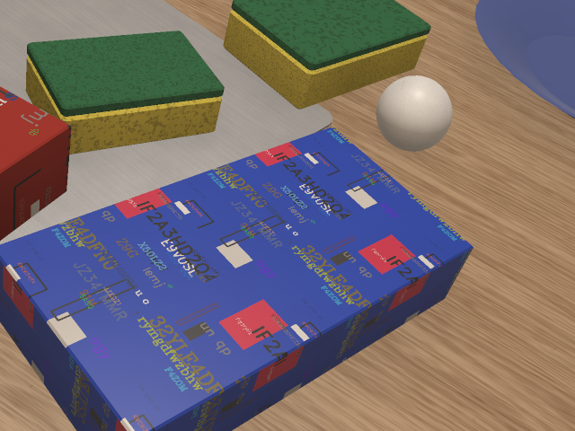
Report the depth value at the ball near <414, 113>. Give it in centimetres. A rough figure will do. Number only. 43
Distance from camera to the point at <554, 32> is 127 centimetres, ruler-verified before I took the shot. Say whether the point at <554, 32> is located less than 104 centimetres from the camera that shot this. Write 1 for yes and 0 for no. 0
